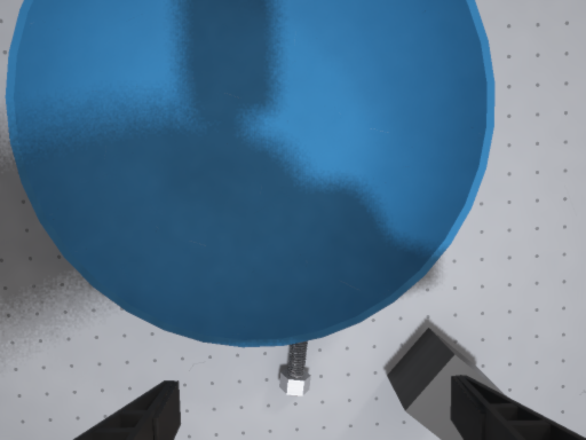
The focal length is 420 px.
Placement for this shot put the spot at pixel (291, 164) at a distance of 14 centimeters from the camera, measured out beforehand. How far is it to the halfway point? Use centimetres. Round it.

7 centimeters

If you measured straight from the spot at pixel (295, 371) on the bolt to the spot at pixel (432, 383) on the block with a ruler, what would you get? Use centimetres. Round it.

4 centimeters

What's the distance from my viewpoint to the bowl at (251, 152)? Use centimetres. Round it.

14 centimeters

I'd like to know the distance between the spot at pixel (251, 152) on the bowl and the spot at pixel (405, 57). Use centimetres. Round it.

6 centimeters

